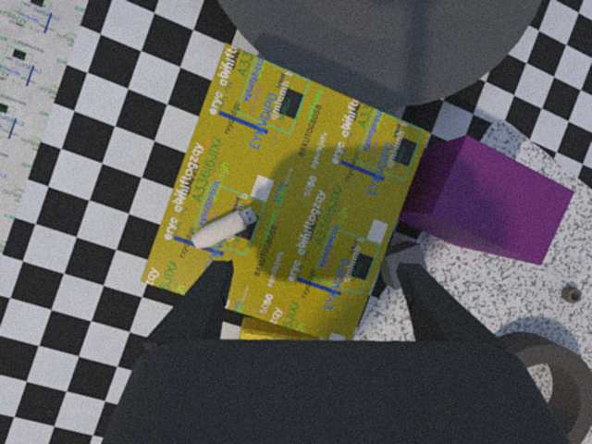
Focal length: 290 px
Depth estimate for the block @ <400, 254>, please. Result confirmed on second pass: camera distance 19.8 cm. 19.8 cm
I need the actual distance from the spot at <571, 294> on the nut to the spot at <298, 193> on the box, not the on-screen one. 24.1 cm
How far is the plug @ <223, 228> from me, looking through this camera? 13.7 cm
